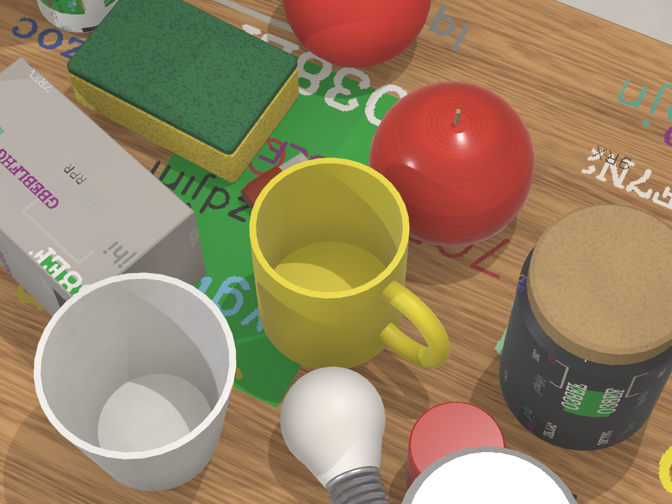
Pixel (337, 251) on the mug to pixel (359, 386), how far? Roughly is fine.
0.1 m

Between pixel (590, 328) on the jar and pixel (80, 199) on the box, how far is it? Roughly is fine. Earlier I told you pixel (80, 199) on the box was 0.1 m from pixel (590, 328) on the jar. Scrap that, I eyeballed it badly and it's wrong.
0.25 m

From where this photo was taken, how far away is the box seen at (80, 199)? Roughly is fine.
0.69 m

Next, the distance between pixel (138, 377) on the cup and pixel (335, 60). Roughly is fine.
0.2 m

